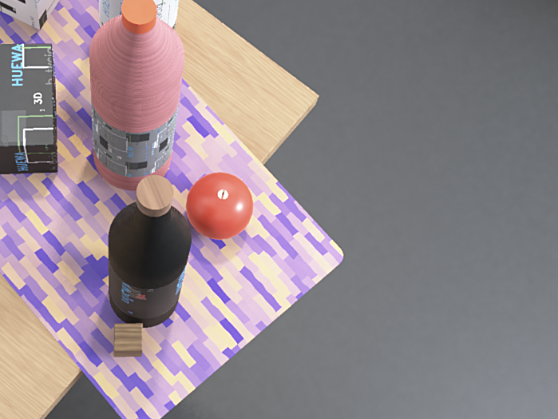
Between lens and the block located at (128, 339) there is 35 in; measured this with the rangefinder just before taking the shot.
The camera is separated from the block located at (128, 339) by 35 in.
